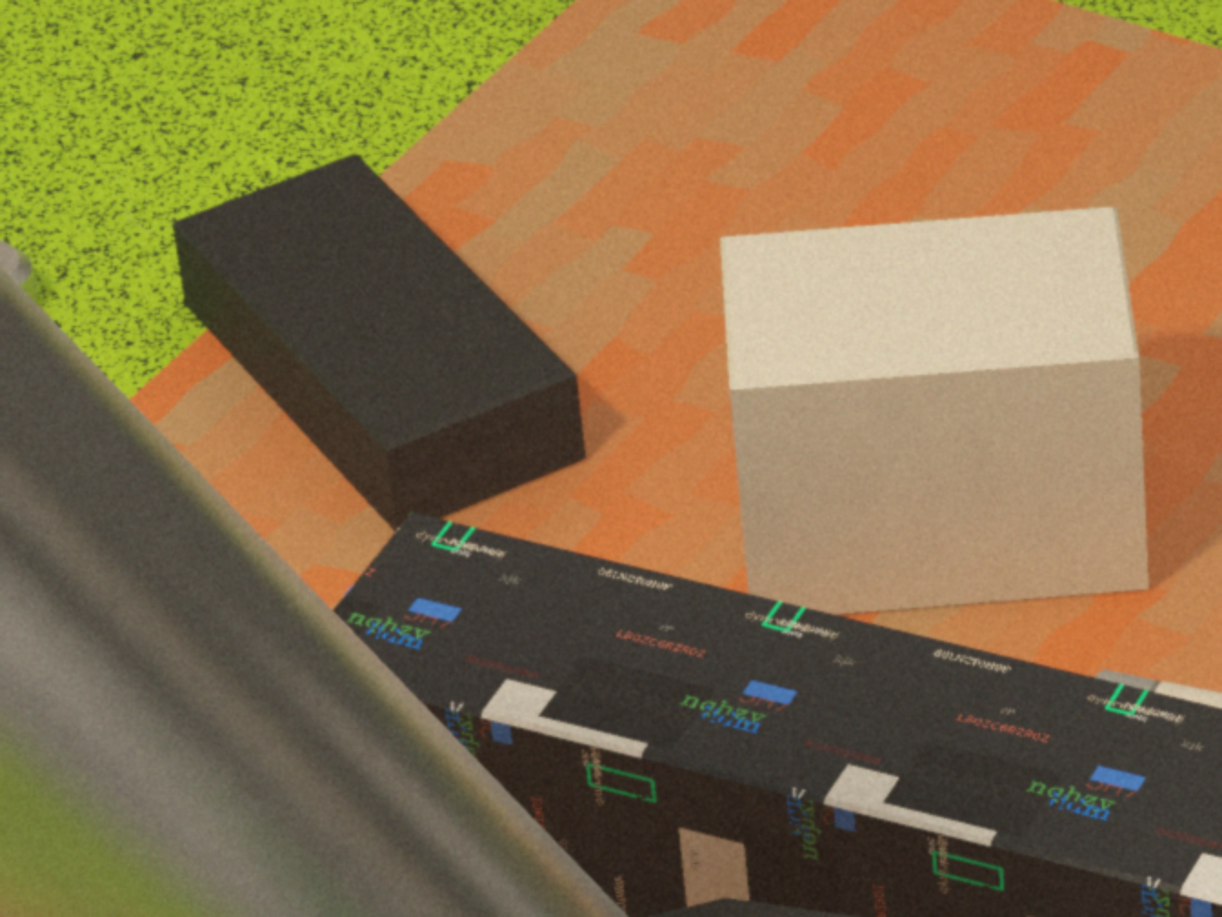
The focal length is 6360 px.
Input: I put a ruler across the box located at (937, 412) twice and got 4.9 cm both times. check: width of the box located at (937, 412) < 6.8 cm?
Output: yes
